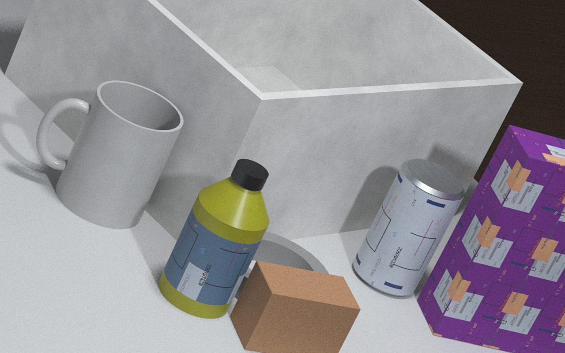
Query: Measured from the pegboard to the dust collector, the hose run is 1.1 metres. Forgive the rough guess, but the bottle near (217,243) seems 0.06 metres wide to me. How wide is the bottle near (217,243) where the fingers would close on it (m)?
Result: Close to 0.07 m.
